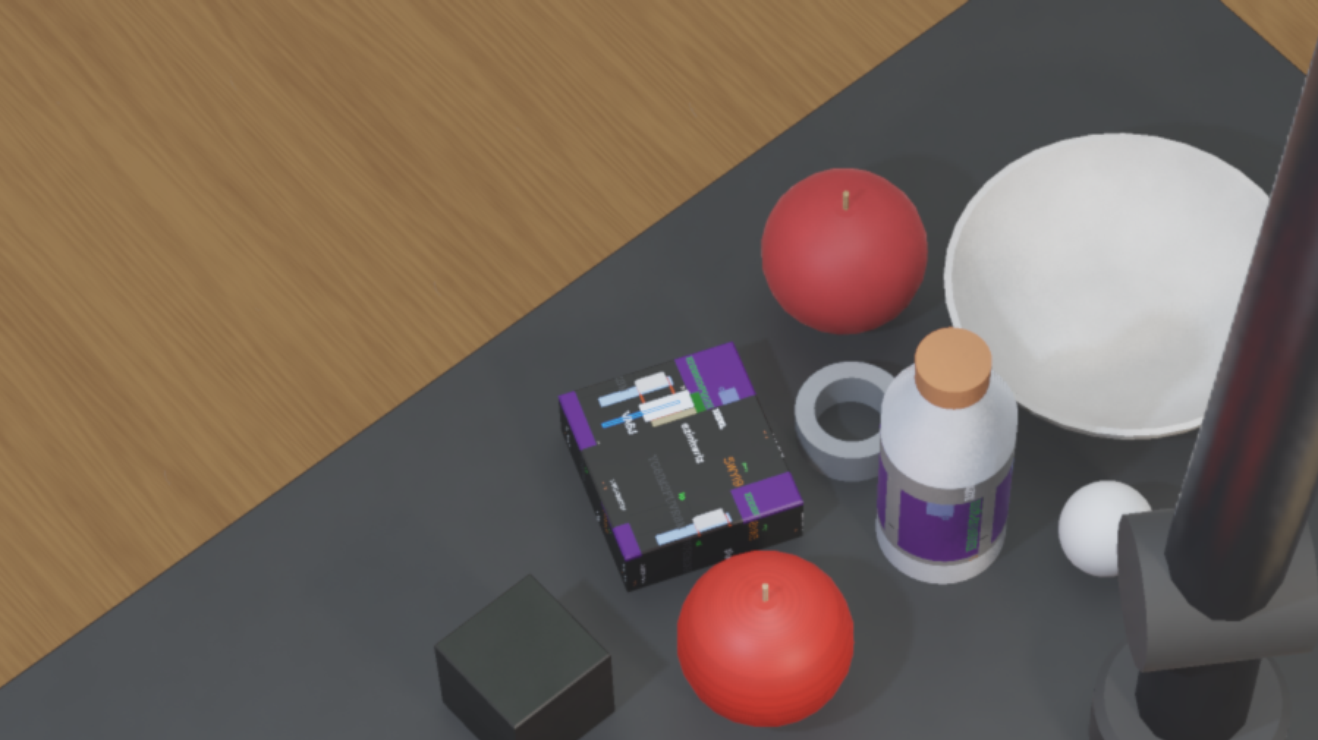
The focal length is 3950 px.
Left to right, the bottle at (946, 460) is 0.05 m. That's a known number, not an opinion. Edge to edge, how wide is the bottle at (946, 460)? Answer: 0.05 m.
